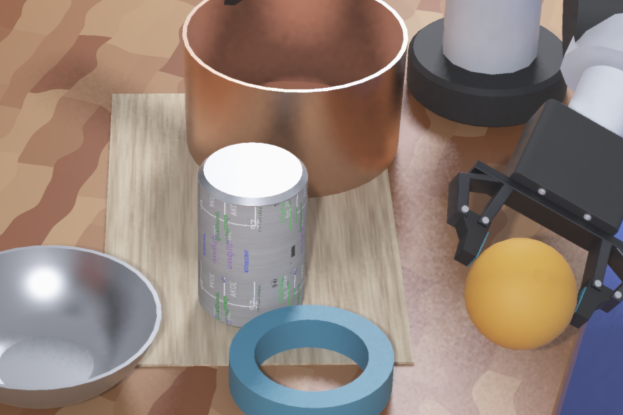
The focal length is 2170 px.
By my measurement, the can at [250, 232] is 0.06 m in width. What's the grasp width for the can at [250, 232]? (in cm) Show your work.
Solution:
Real size = 6.0 cm (as stated)
So the width is 6.0 cm.
